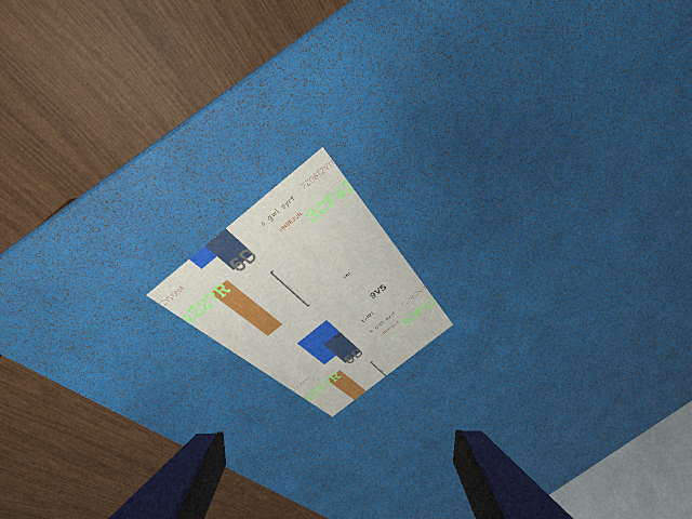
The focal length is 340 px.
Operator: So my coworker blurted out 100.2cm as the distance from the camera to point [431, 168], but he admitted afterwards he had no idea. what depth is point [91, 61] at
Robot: Approximately 73cm.
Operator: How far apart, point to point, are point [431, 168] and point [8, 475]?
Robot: I'd say 168.5cm.
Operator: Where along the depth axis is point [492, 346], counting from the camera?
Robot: Depth: 51.4cm.
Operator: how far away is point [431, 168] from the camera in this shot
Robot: 34.2cm from the camera.
